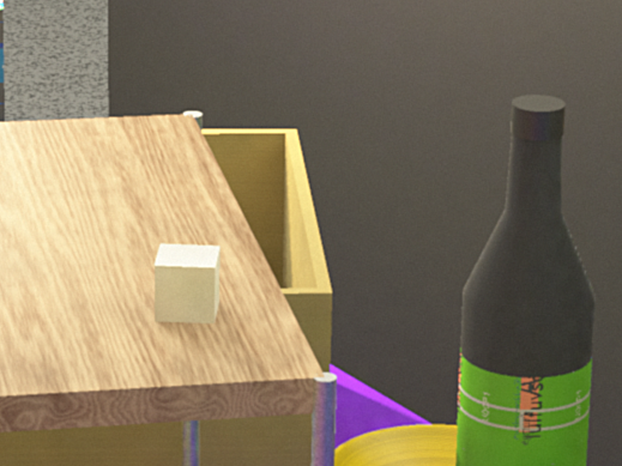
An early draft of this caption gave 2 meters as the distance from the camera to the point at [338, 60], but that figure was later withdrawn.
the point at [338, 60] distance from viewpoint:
2.6 meters.
